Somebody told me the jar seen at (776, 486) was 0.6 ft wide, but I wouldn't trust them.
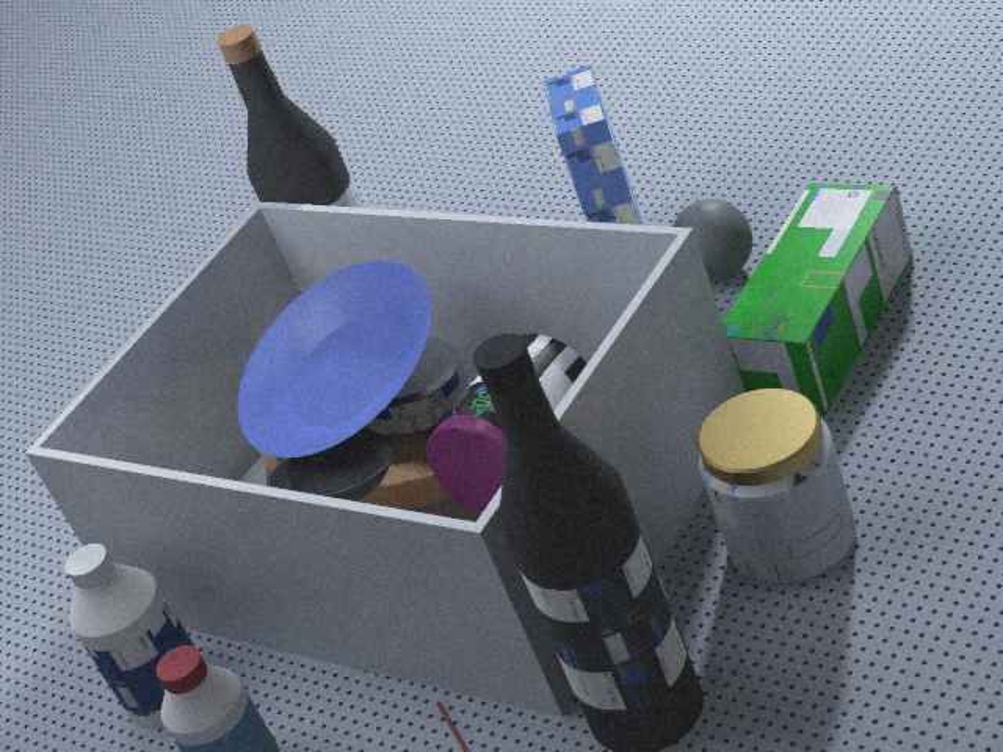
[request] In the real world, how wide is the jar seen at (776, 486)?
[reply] 0.3 ft
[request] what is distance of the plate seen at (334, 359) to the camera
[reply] 4.7 ft
